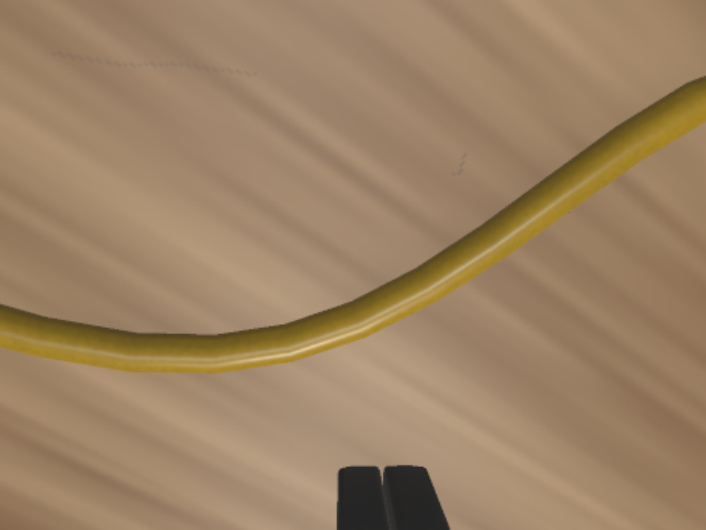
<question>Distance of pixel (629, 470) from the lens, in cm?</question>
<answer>10.6 centimetres</answer>
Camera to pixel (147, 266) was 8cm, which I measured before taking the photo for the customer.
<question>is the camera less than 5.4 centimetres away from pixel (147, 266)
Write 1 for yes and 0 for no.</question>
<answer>0</answer>
